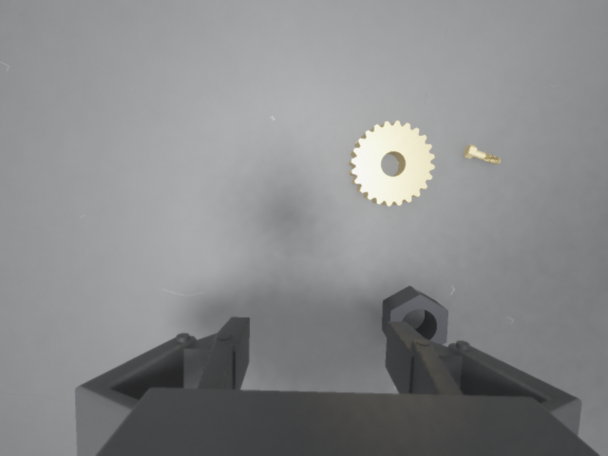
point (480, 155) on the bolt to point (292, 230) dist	137 mm
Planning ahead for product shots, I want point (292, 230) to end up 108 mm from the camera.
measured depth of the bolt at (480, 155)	209 mm
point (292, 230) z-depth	219 mm
